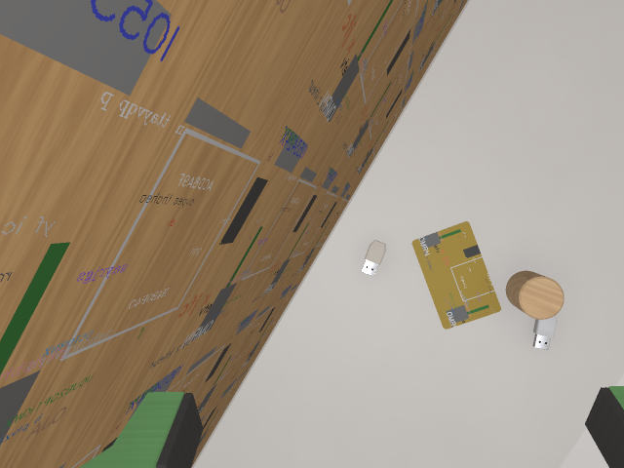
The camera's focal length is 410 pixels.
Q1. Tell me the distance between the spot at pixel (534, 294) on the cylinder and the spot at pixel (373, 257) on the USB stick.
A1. ~13.4 centimetres

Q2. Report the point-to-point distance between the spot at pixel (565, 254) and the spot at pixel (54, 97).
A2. ~37.3 centimetres

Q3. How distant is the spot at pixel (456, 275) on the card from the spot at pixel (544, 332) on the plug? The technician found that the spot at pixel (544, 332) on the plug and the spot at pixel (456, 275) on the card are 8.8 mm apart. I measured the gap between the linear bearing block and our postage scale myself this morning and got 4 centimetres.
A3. That 8.8 mm doesn't fit this picture. I'd estimate 8.8 centimetres.

